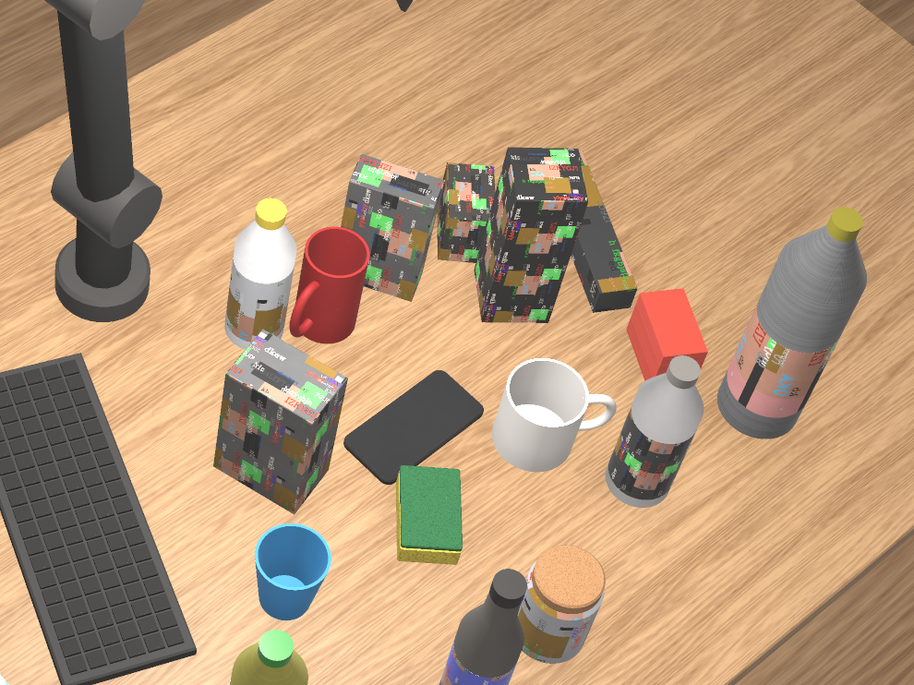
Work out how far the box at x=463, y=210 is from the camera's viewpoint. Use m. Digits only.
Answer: 2.33
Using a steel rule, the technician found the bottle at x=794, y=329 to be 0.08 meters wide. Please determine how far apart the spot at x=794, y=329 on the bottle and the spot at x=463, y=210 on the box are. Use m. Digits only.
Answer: 0.35
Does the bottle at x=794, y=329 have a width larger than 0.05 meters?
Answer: Yes.
